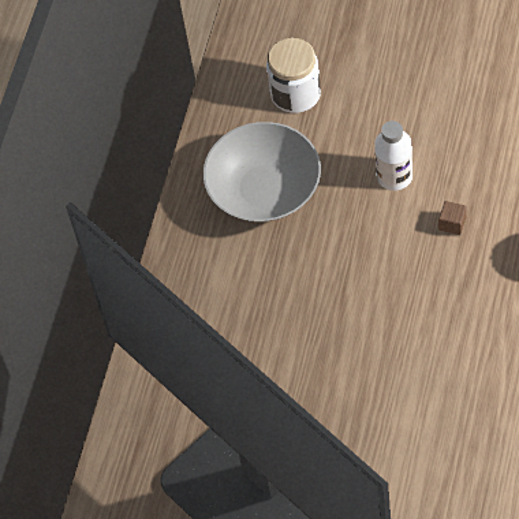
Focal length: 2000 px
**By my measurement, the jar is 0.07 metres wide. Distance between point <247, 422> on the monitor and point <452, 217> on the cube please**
About 0.52 metres.

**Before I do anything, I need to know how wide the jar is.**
0.07 metres.

